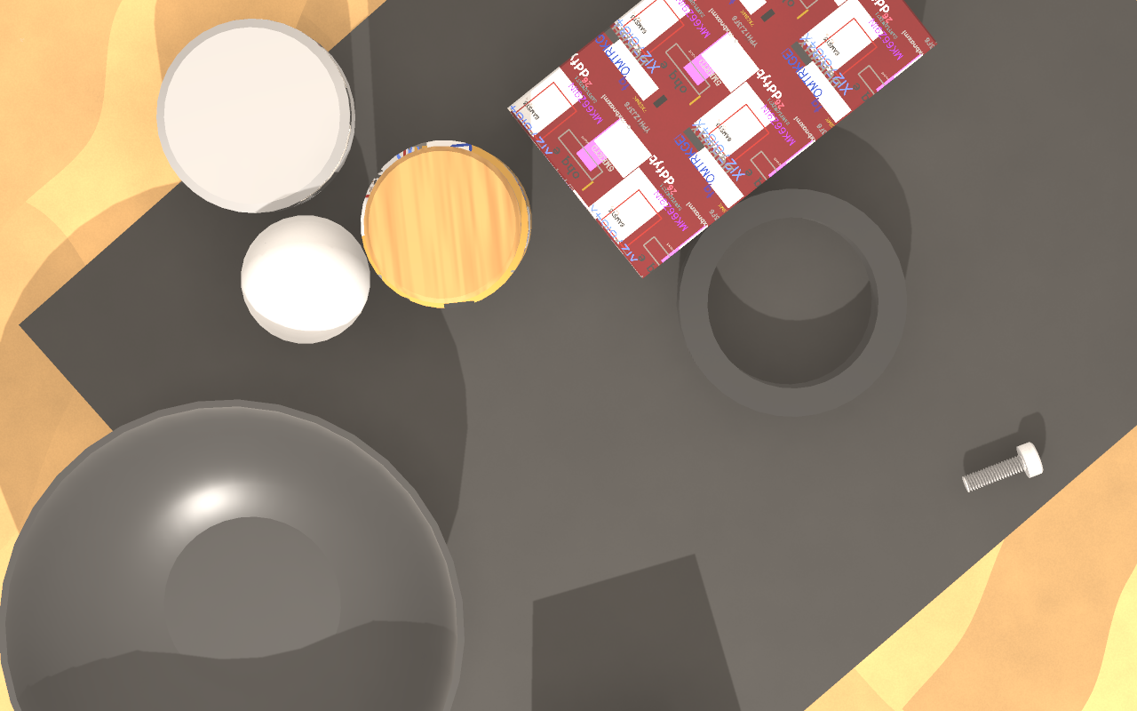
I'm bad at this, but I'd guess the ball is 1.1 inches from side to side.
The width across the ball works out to 2.2 inches.
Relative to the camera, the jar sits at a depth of 38.4 inches.
